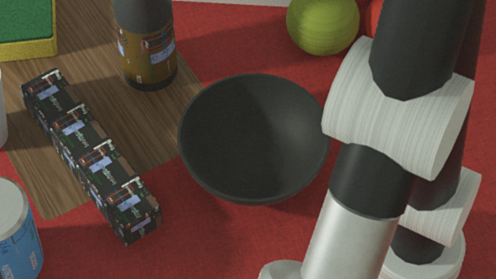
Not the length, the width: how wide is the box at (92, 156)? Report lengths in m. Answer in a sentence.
Measured across, the box at (92, 156) comes to 0.05 meters.
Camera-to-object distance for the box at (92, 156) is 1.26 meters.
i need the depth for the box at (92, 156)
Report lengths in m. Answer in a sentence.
Seen from the camera, the box at (92, 156) lies at a depth of 1.26 meters.
